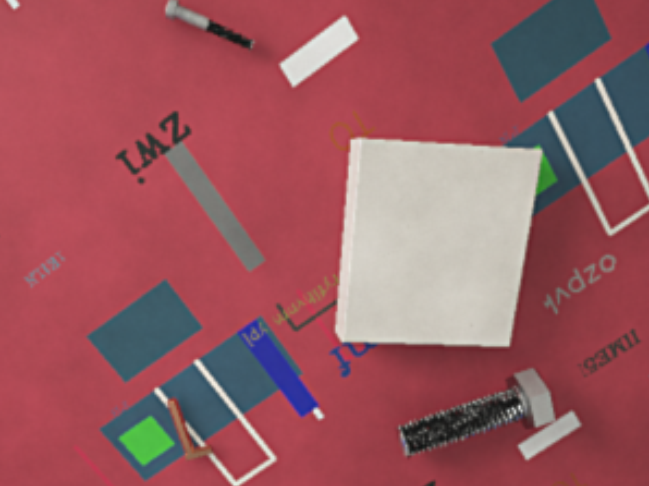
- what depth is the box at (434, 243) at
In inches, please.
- 13.1 inches.
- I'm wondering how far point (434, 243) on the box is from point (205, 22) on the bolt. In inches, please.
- 5.9 inches.
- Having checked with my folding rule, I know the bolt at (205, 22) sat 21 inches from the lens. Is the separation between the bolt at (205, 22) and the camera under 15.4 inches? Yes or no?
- No.
